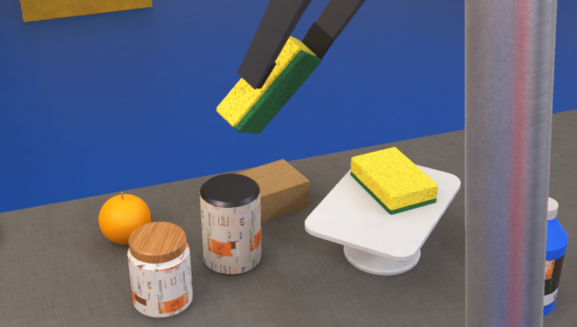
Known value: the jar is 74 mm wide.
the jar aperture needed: 74 mm.
